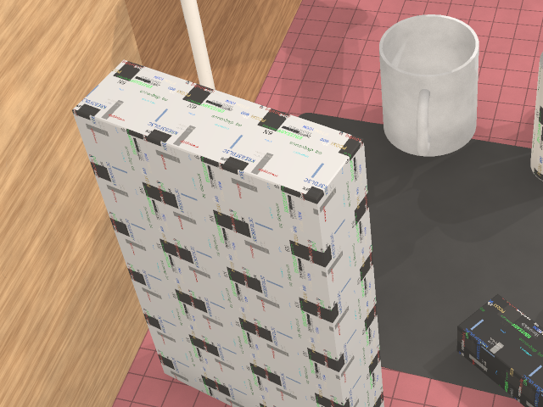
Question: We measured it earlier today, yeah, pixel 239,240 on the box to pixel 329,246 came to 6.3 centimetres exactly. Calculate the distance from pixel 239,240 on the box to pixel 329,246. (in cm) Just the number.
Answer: 6.3

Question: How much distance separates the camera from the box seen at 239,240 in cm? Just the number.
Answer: 61.1

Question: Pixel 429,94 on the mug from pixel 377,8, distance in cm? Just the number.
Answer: 25.2

